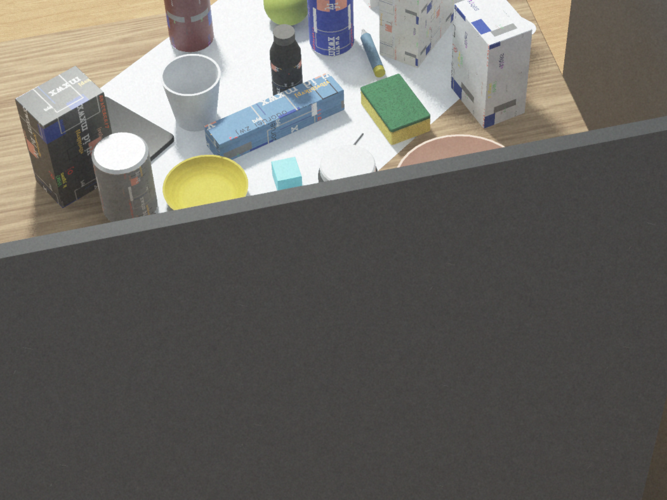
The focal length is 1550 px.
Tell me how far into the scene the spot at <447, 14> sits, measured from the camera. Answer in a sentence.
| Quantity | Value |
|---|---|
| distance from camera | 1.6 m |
The answer is 1.6 m.

